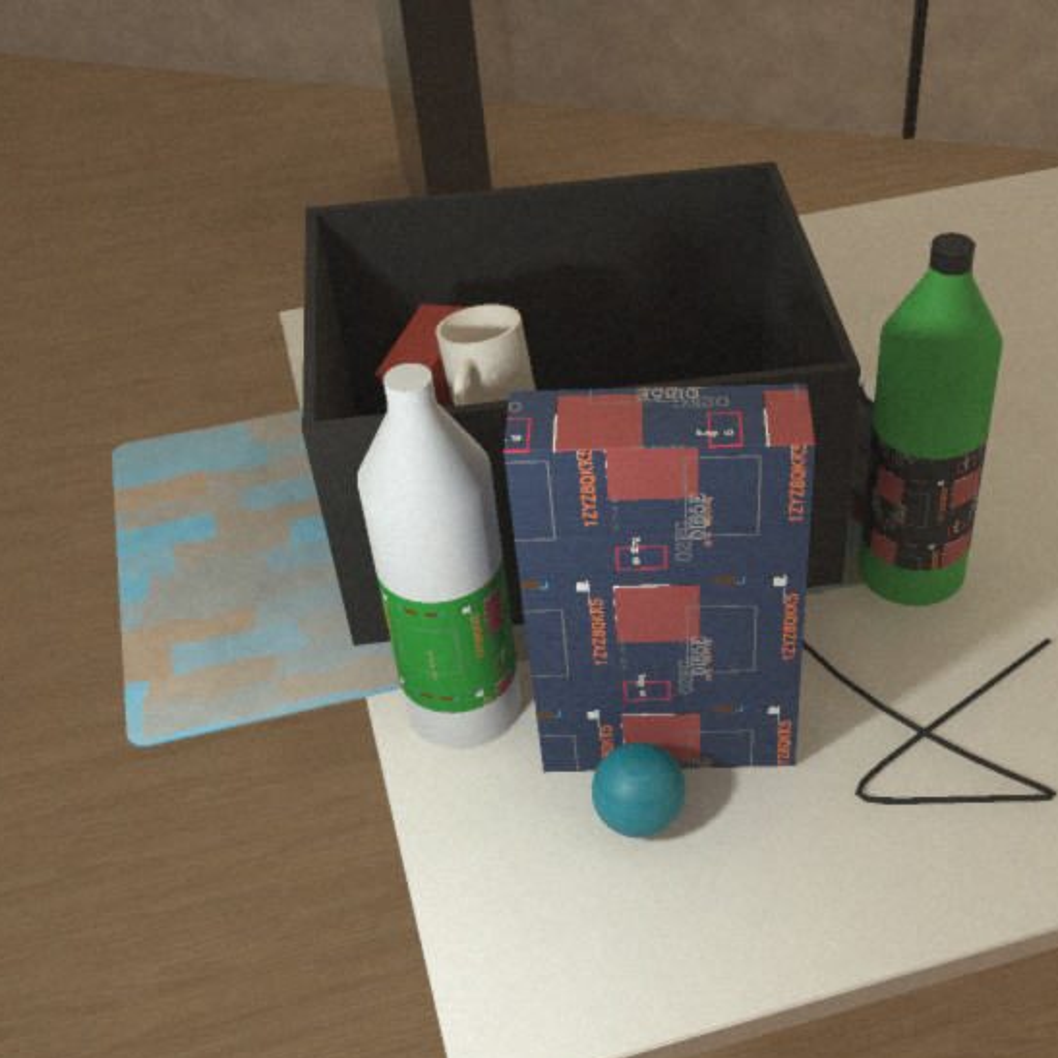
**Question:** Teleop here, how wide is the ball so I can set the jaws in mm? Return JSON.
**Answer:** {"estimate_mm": 64}

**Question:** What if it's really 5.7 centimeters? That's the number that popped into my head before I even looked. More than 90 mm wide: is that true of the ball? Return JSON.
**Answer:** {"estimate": false}

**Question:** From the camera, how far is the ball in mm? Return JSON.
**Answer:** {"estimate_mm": 1044}

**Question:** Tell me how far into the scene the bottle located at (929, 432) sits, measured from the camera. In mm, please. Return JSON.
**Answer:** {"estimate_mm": 1118}

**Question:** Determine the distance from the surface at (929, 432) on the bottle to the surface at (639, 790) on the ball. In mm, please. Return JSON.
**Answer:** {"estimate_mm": 335}

